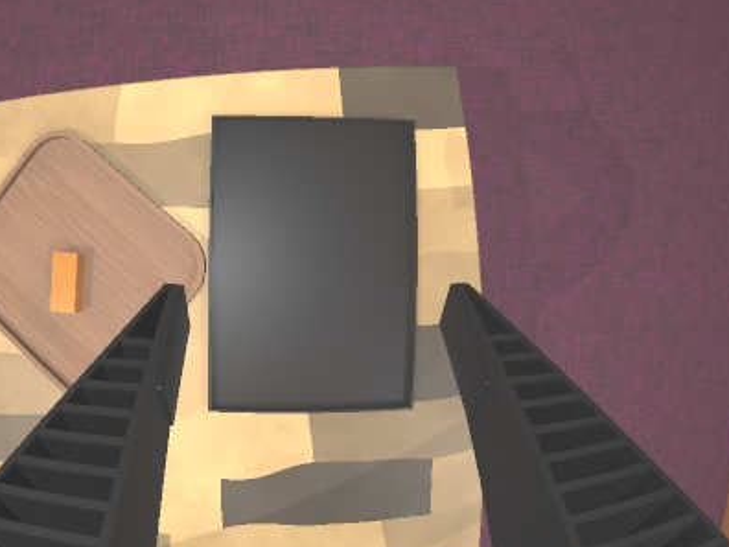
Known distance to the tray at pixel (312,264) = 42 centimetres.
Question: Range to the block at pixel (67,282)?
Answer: 36.5 centimetres

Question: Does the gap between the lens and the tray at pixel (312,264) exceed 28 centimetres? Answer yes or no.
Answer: Yes

